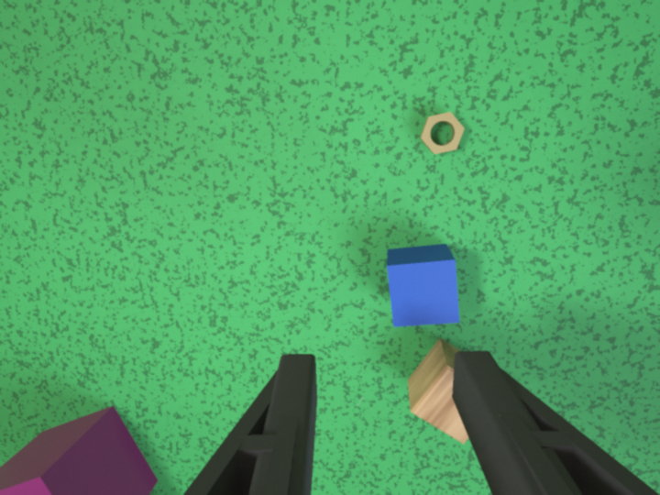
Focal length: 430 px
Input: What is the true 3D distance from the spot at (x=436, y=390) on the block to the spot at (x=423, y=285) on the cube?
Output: Approximately 40 millimeters.
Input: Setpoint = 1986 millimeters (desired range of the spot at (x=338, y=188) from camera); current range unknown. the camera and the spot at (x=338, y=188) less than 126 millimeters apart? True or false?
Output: False.
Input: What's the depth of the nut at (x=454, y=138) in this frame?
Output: Approximately 147 millimeters.
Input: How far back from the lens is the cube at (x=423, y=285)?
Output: Approximately 146 millimeters.
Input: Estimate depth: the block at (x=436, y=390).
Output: Approximately 154 millimeters.
